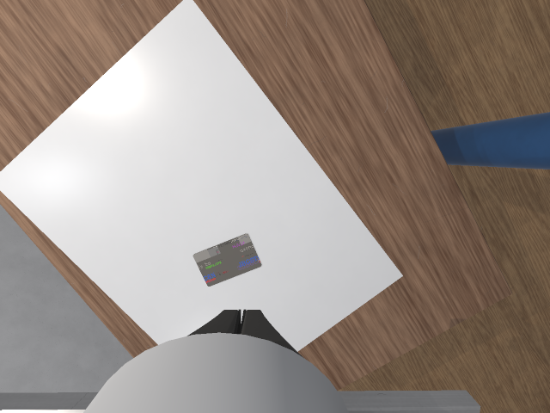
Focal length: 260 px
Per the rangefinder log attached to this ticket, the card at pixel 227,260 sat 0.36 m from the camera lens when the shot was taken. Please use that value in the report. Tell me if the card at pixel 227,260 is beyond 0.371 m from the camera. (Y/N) N.
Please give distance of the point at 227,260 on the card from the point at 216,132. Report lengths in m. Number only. 0.168
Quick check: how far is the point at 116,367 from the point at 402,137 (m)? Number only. 0.816
